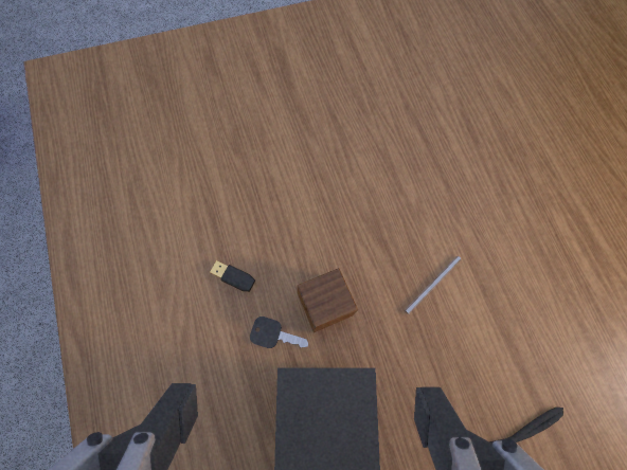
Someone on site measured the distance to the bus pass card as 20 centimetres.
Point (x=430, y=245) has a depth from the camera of 38 centimetres.
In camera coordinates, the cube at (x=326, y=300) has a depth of 32 centimetres.
